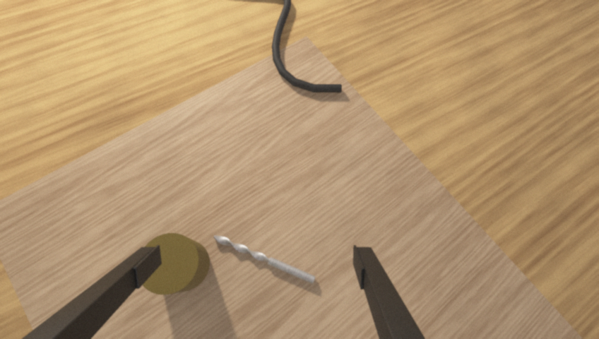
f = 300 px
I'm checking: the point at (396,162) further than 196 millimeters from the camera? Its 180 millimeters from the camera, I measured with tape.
no
